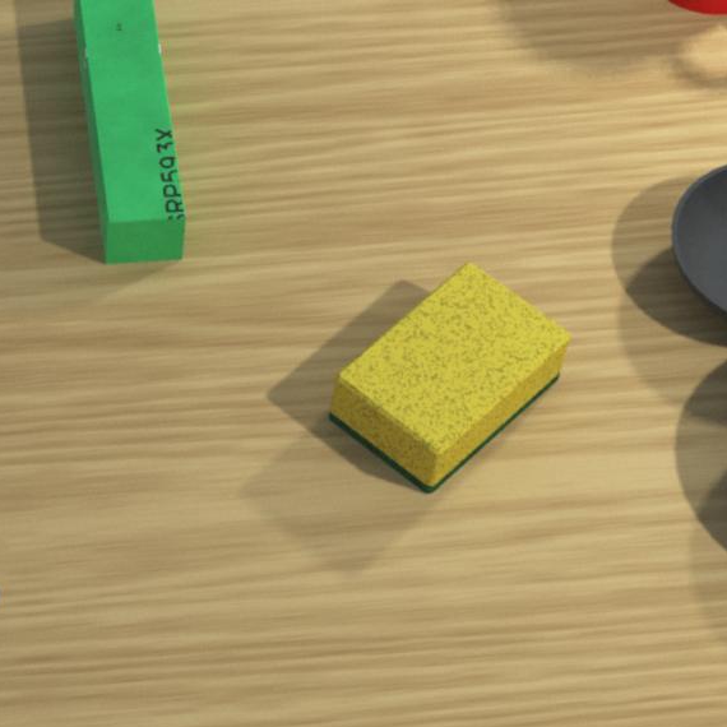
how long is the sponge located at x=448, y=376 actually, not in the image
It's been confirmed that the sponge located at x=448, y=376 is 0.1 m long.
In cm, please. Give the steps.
Actual size = 10.0 cm, as given
There's nothing to calculate: the length is 10.0 cm.
